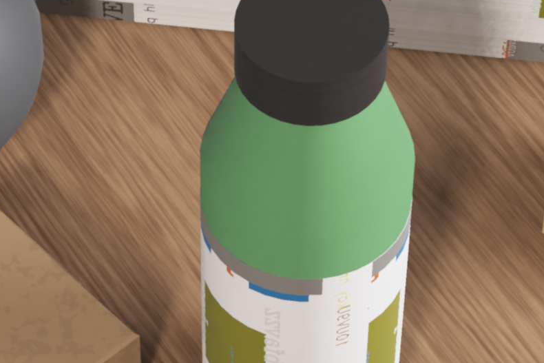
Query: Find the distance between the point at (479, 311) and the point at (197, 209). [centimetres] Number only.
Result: 7.3
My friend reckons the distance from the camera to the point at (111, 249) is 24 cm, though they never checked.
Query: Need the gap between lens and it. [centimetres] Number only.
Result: 67.3
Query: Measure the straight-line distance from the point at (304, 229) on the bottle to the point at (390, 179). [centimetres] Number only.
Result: 2
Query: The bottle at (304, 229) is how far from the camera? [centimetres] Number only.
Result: 55.9
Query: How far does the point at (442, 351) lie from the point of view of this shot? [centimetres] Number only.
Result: 65.6
